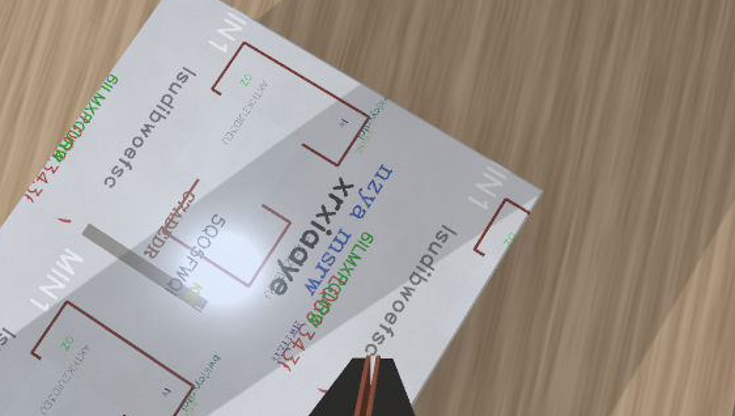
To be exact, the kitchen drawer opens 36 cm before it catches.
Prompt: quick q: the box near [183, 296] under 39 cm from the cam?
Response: Yes.

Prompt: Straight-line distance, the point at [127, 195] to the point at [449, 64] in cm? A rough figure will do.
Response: About 16 cm.

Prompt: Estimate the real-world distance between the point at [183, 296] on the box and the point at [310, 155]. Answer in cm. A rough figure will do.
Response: About 7 cm.

